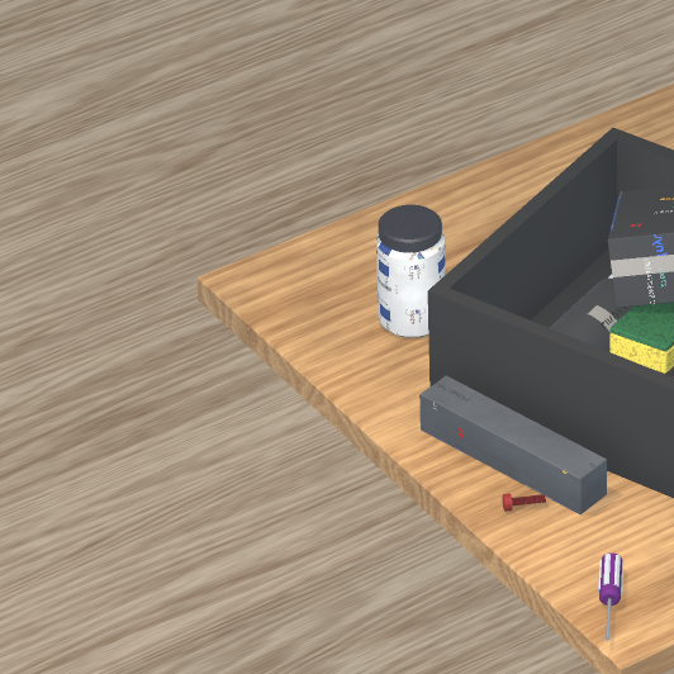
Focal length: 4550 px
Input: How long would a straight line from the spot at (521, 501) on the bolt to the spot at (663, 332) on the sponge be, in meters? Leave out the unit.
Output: 0.2
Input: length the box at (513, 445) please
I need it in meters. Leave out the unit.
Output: 0.2
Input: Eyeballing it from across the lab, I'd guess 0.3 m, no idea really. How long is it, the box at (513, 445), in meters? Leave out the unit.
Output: 0.2
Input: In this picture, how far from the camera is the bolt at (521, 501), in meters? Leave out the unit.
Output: 3.9
